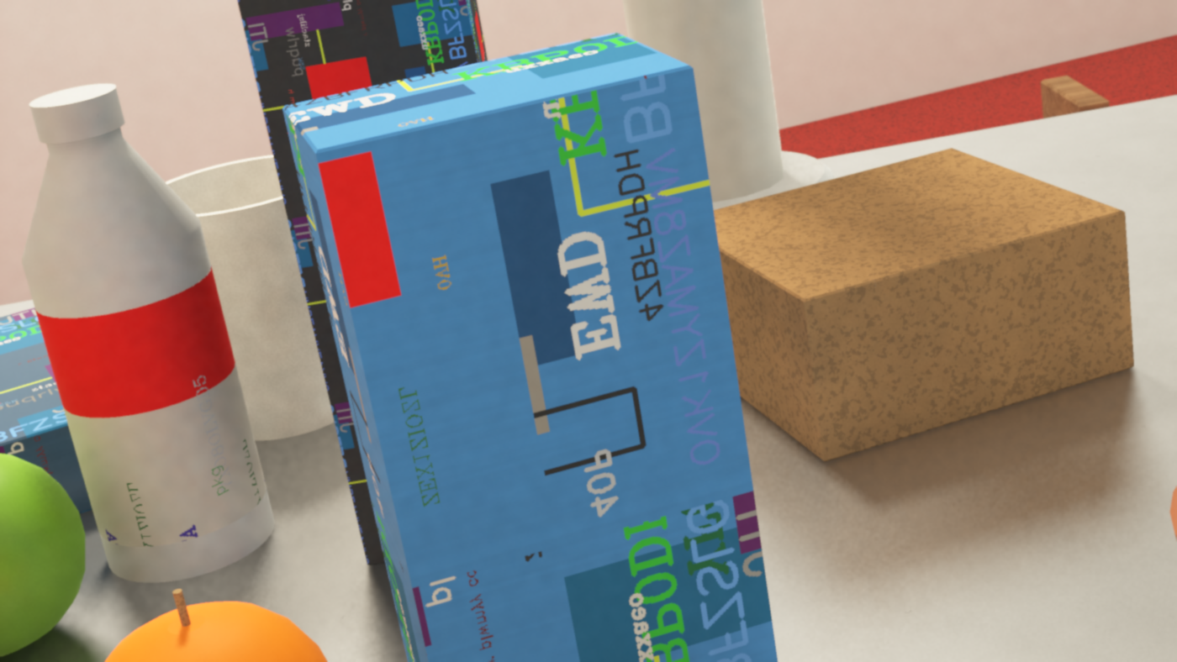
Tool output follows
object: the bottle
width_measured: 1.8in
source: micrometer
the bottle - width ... 1.8in.
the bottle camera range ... 18in.
